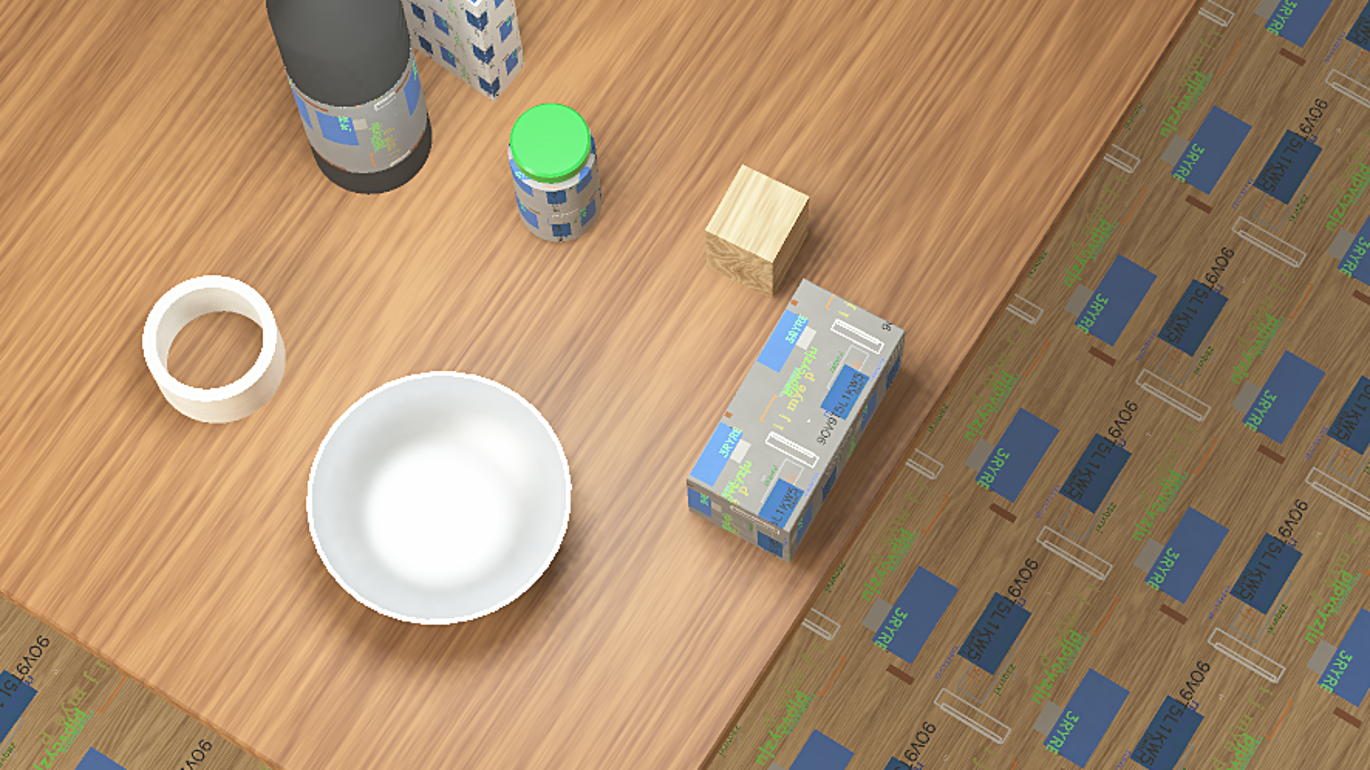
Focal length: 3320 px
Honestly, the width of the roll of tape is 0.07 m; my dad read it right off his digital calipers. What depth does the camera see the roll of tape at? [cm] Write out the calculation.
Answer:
Physical size ≈ 7.0 cm (given)
Endpoints: (155, 379), (272, 320)
Size in the image = sqrt((272 - 155)^2 + (379 - 320)^2) = 131 px
Depth = focal length * physical size / size in the image = 3320 * 7.0 / 131 = 177.4 cm
